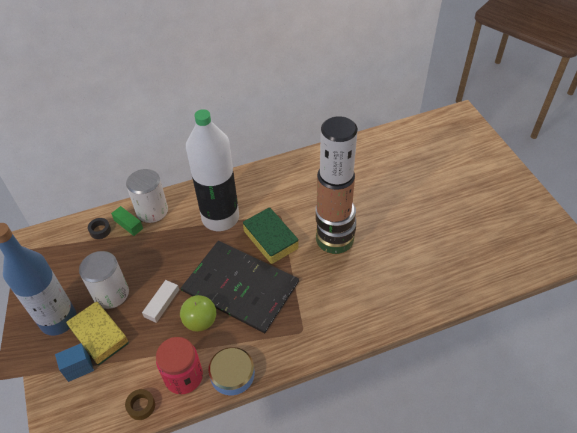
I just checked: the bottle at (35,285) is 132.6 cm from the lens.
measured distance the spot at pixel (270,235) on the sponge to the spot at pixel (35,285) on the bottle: 60 cm
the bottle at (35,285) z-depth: 132.6 cm
